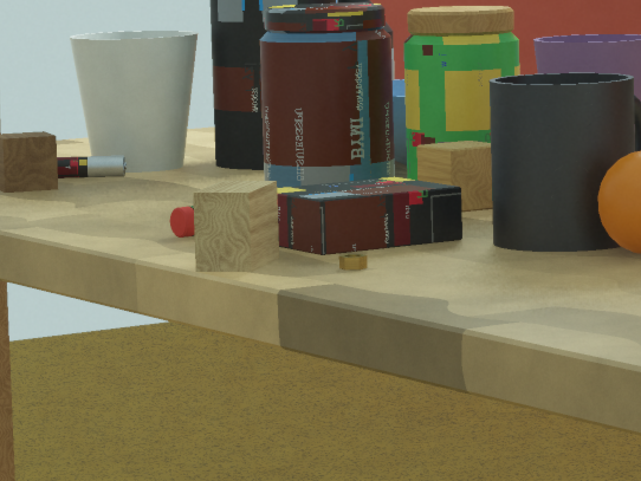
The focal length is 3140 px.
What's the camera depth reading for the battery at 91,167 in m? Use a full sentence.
Seen from the camera, the battery at 91,167 lies at a depth of 2.12 metres.
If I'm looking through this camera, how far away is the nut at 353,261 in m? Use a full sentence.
The distance from the camera to the nut at 353,261 is 1.64 metres.
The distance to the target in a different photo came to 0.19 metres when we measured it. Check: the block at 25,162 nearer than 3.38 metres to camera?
Yes
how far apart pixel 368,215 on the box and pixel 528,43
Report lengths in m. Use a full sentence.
The distance from pixel 368,215 on the box to pixel 528,43 is 5.16 metres.
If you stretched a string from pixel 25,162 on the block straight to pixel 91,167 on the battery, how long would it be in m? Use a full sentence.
The distance from pixel 25,162 on the block to pixel 91,167 on the battery is 0.08 metres.
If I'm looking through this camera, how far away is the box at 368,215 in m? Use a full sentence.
The distance from the camera to the box at 368,215 is 1.71 metres.
